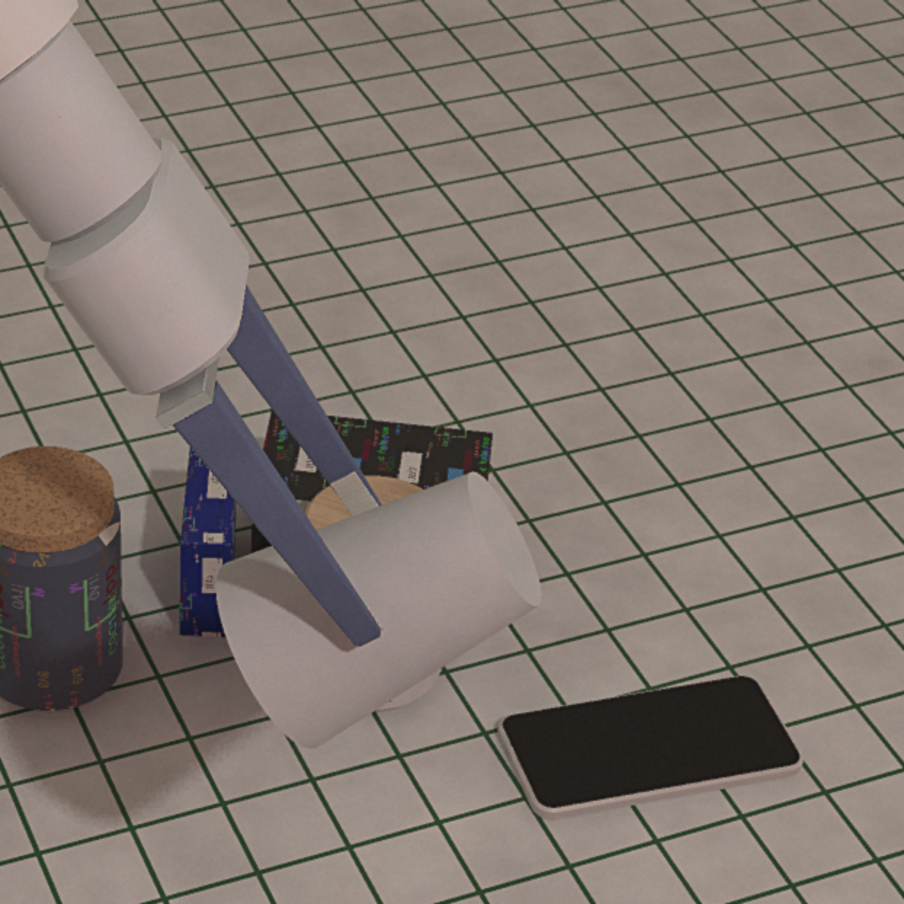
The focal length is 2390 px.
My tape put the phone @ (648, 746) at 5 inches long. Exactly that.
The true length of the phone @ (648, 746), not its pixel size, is 5 inches.
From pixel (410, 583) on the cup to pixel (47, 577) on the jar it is 12 inches.
